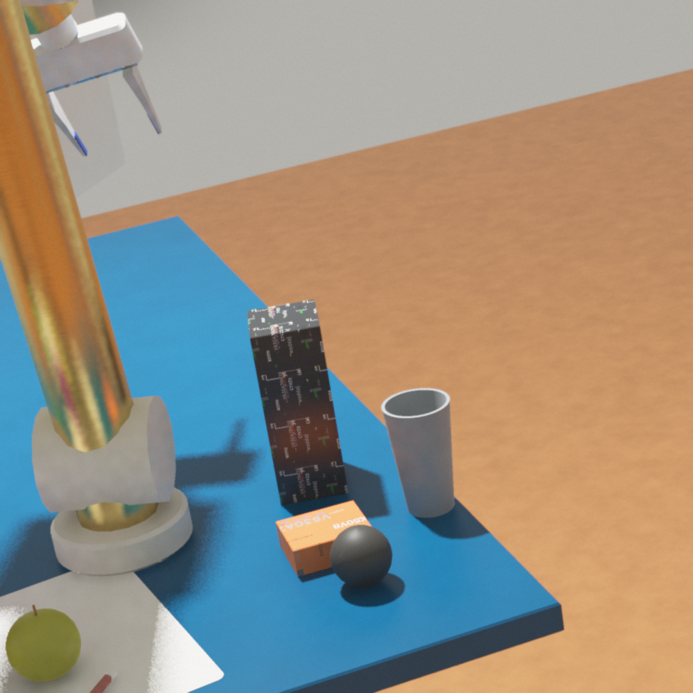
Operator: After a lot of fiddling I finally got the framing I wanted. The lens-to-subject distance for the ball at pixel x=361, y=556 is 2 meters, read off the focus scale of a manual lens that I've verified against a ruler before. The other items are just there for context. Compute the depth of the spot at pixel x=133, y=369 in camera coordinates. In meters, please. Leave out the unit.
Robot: 2.78
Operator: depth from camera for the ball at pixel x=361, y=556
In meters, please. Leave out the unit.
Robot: 2
